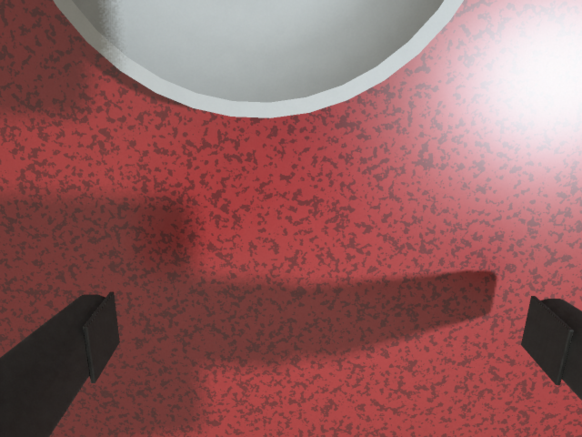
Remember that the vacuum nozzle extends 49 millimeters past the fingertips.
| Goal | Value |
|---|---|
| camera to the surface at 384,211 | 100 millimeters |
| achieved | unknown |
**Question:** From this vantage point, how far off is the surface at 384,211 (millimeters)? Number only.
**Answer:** 112

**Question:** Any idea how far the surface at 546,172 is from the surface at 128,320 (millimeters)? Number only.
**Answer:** 115

